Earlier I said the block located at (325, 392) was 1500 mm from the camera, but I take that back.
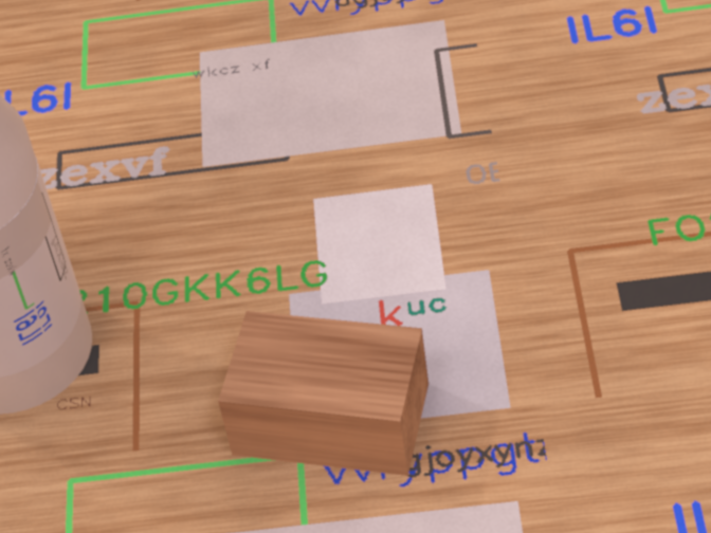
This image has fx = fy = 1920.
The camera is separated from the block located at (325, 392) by 457 mm.
